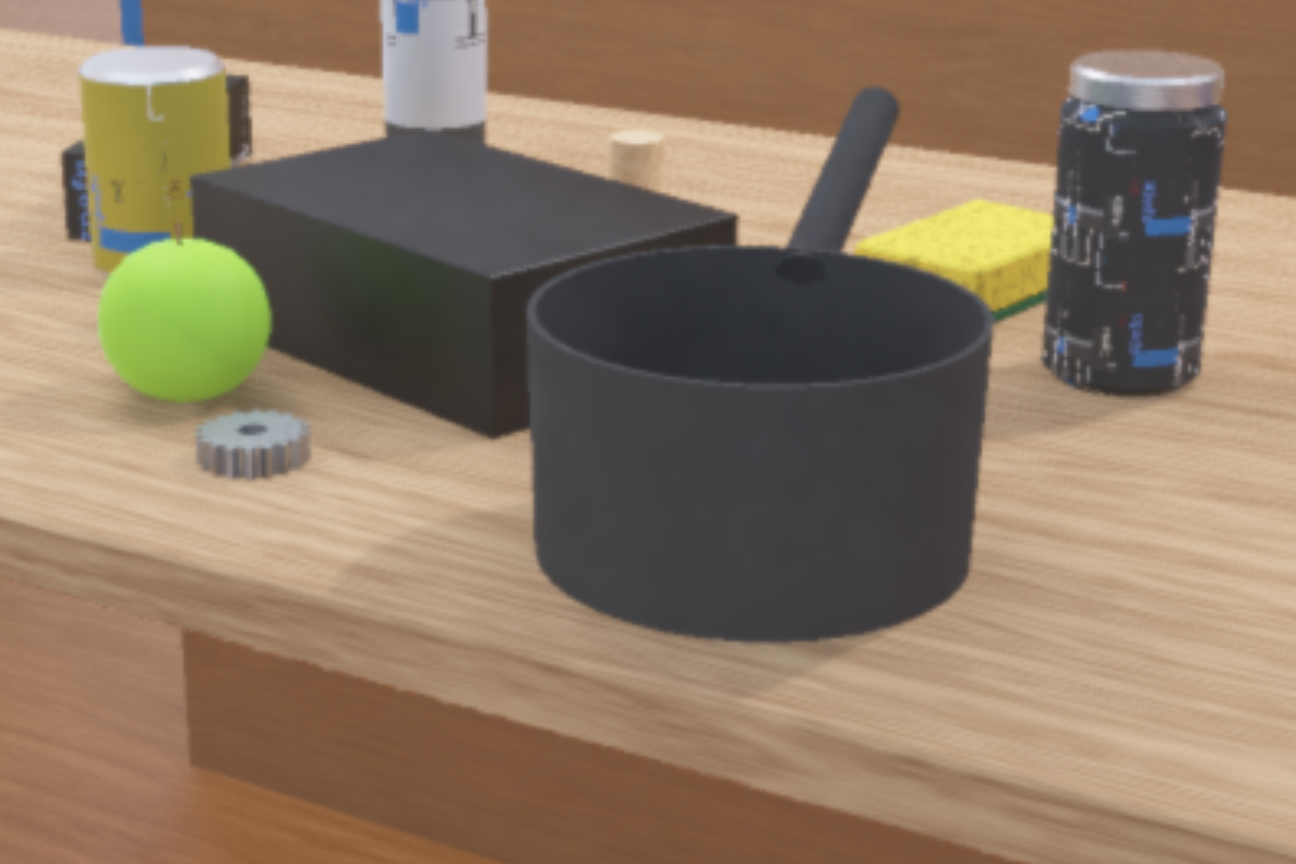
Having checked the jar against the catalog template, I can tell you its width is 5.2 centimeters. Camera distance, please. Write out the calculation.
Physical size = 5.2 cm (from the question)
Opposite edges: (1054, 215), (1213, 231)
Apparent size = sqrt((1213 - 1054)^2 + (231 - 215)^2) = 160 px
Focal length ≈ 2350 px
Depth = focal length * physical size / apparent size = 2350 * 5.2 / 160 = 76.4 cm
